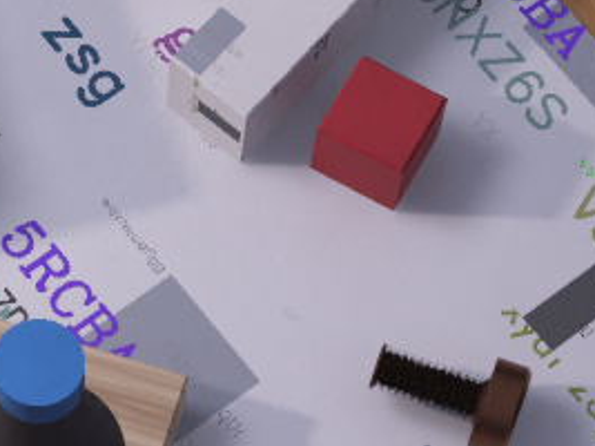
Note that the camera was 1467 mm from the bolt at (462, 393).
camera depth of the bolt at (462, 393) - 1467 mm
